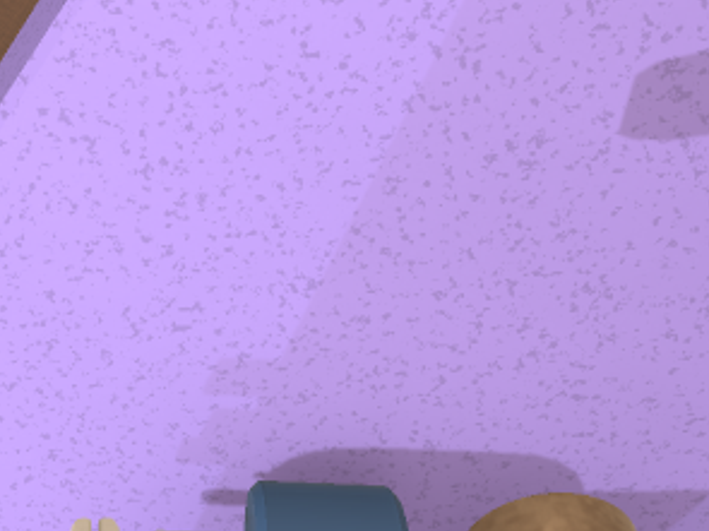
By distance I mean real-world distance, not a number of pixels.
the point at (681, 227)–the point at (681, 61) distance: 3.2 cm
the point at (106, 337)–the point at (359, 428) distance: 5.4 cm
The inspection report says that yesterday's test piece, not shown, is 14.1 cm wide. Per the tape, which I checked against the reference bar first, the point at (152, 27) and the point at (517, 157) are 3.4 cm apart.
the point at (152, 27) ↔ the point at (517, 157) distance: 3.4 cm
